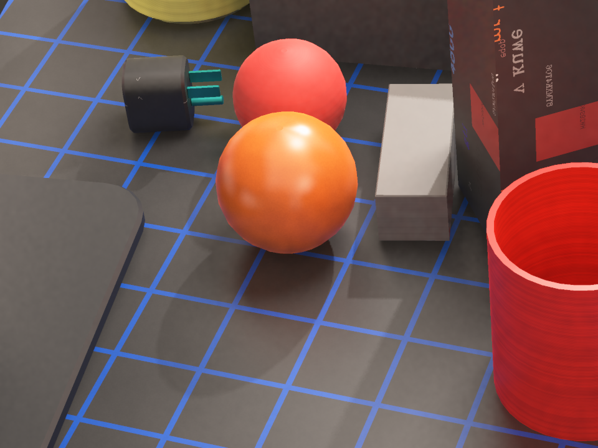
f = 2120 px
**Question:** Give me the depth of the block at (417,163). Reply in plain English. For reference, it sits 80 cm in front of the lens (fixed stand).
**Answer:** Based on your figure, 80 cm.

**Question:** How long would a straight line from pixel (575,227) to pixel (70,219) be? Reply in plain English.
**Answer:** I get 20.2 cm.

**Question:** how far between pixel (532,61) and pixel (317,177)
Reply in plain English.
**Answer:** I get 9.3 cm.

